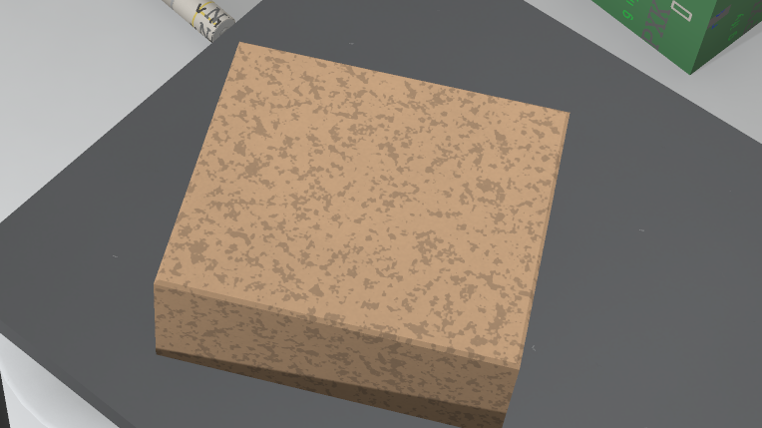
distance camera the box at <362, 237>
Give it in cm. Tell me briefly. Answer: Roughly 35.4 centimetres from the viewpoint.
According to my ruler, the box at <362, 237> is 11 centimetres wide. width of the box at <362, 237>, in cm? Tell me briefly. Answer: The stated value is 11 centimetres.
